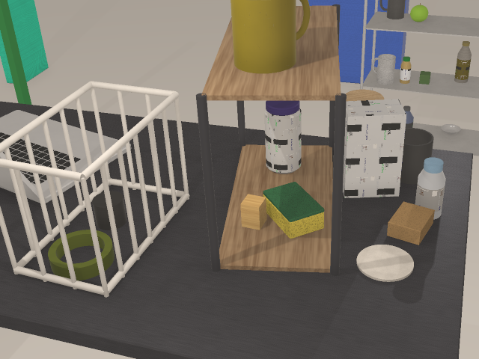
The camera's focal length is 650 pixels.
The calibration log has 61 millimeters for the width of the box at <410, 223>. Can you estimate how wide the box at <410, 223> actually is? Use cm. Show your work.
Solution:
Real size = 6.1 cm (given)
No estimate is needed, so the answer is 6.1 cm.
